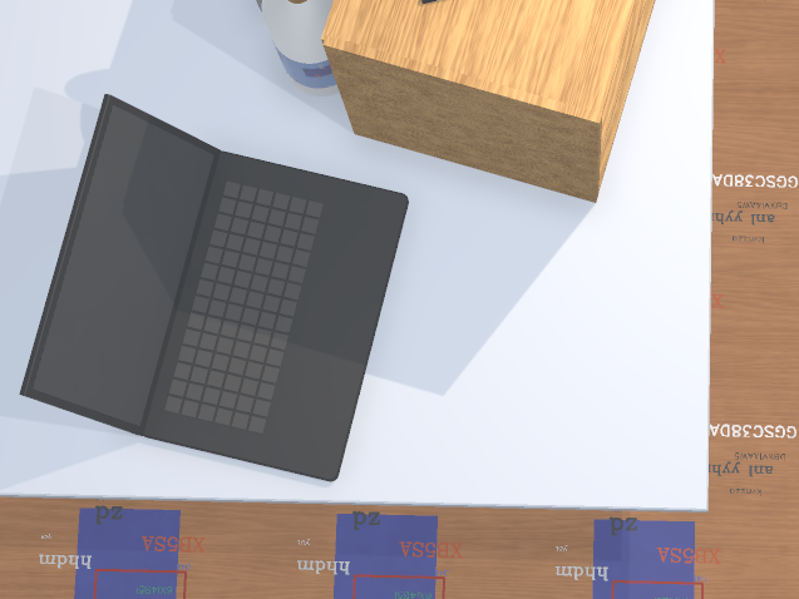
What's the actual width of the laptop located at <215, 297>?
About 37 cm.
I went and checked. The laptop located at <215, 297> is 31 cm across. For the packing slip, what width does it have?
31 cm.
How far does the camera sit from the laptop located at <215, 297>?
About 262 cm.
